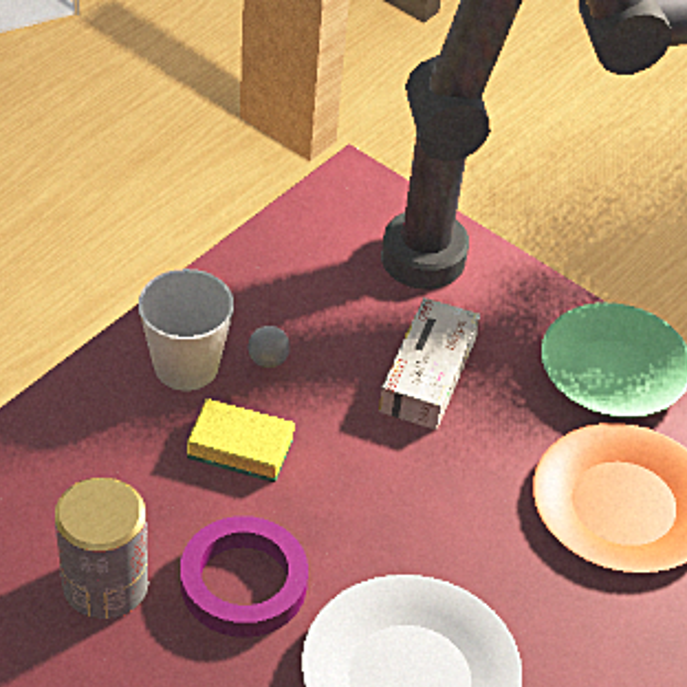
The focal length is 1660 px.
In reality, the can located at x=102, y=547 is 0.2ft wide.
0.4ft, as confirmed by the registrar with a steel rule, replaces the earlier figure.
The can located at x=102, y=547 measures 0.4ft across.
